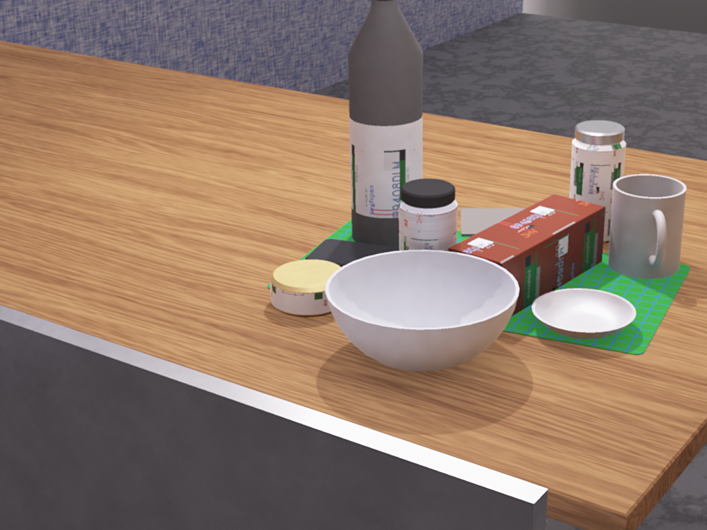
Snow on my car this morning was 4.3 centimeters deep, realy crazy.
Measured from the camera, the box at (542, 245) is 136 centimeters away.
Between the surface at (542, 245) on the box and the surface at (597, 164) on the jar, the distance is 18 centimeters.
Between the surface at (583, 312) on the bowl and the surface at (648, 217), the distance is 15 centimeters.
